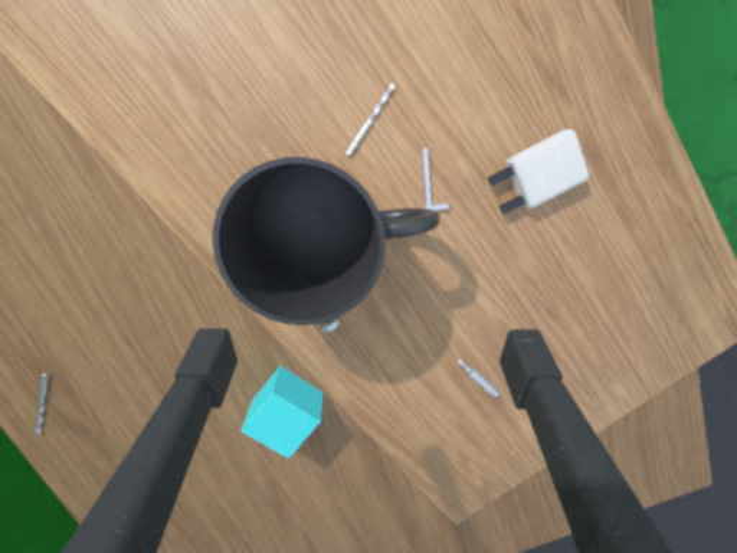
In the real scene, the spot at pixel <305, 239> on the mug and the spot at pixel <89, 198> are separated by 146 mm, point to point.
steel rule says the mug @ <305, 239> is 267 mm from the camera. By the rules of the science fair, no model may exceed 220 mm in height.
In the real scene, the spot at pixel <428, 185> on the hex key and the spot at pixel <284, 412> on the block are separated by 188 mm, point to point.
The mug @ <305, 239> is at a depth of 267 mm.
